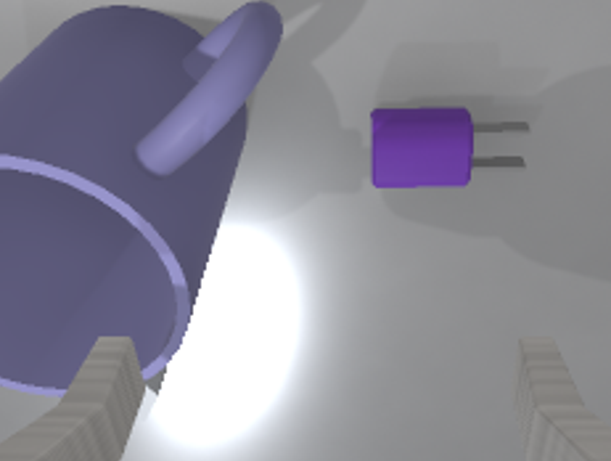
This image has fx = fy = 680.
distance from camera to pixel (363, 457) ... 33 cm
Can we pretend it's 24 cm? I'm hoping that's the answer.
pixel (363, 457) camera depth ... 33 cm
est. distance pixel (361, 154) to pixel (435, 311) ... 8 cm
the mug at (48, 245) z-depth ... 21 cm
